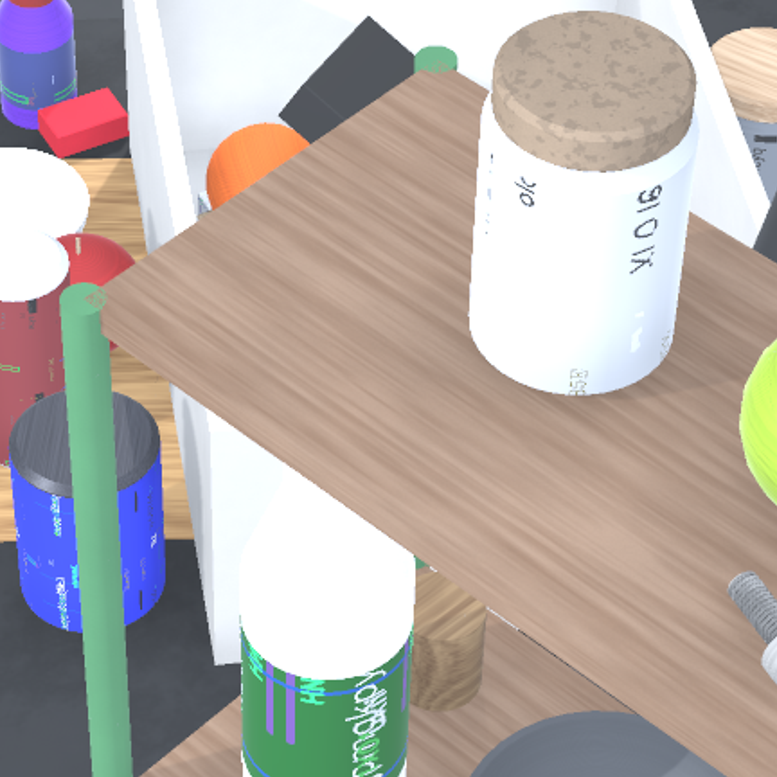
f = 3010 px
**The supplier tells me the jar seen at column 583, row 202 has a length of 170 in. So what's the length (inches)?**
170 in can't be right. It looks like about 4.6 in.

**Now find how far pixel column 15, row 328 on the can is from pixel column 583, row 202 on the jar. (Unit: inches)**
28 in

